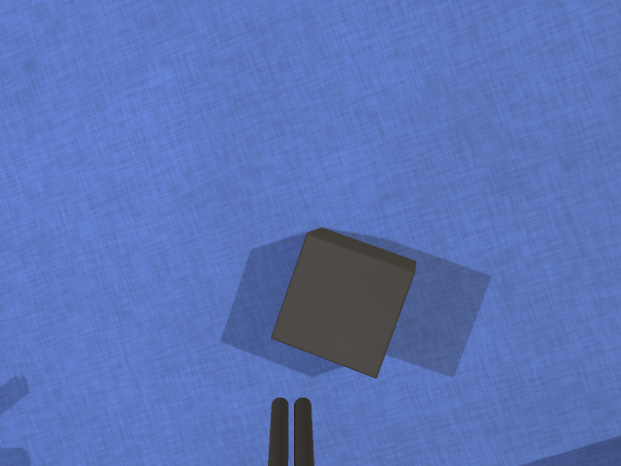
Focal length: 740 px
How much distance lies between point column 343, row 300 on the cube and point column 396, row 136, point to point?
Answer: 0.09 m
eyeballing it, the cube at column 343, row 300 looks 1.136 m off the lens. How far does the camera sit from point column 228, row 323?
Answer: 0.372 m
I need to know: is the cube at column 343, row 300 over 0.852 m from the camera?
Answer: no
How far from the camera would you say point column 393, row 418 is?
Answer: 0.363 m
